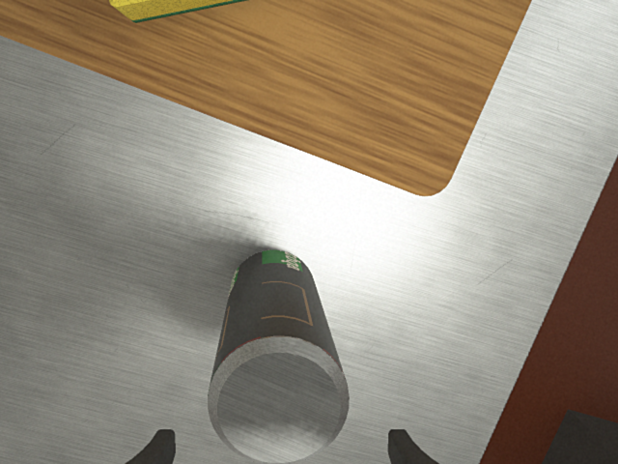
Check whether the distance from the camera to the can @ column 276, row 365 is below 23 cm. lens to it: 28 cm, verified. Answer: No.
